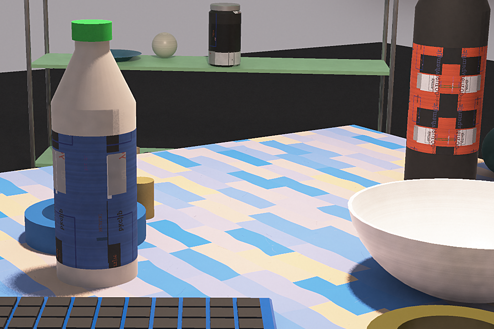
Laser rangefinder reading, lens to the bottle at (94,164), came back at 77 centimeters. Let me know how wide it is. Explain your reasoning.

Distance ≈ 77.0 cm, as given
Opposite edges: (52, 154), (136, 153)
Span in pixels = √((136 - 52)² + (154 - 153)²) = 84 px
Focal length ≈ 1020 px
Physical span = distance × span in pixels / focal length = 77.0 × 84 / 1020 = 6.3 cm
